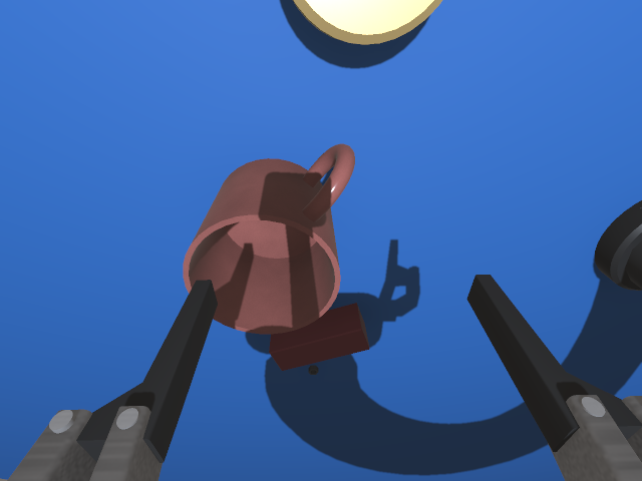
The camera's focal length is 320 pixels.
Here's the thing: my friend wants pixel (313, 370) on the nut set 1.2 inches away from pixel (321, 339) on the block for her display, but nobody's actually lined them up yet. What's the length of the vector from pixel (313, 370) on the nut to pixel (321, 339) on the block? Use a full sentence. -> Measured point to point, pixel (313, 370) on the nut and pixel (321, 339) on the block are 3.7 inches apart.
